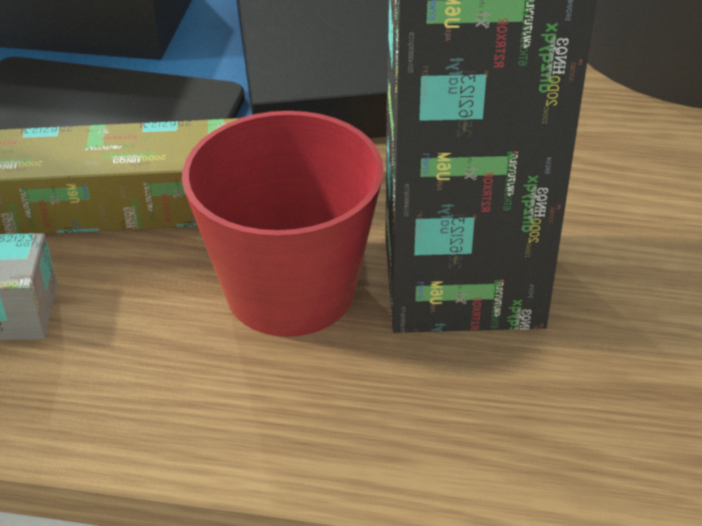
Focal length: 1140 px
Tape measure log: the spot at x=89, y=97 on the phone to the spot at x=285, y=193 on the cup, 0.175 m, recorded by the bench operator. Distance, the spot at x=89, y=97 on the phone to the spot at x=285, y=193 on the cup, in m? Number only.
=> 0.175
